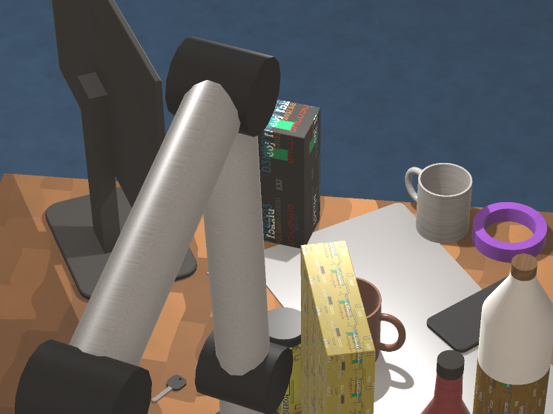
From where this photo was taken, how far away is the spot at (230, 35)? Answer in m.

4.05 m

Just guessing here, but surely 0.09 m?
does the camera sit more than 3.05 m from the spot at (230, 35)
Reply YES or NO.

YES

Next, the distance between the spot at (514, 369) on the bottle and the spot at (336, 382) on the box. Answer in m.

0.24 m

